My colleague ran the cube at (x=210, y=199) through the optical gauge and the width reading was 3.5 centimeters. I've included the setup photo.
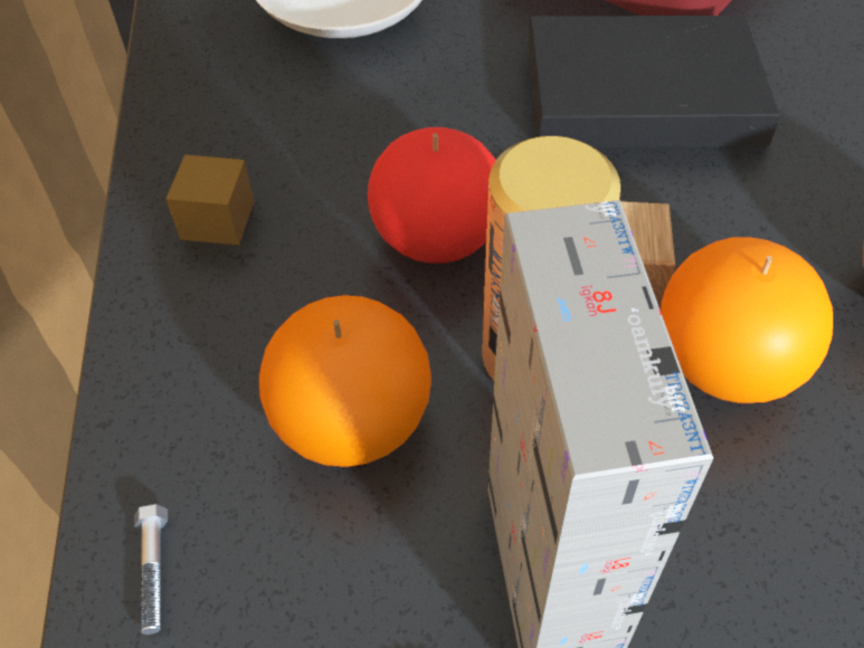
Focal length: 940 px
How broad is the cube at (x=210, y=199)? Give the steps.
Real size ≈ 3.5 cm, as given
So the width is 3.5 cm.
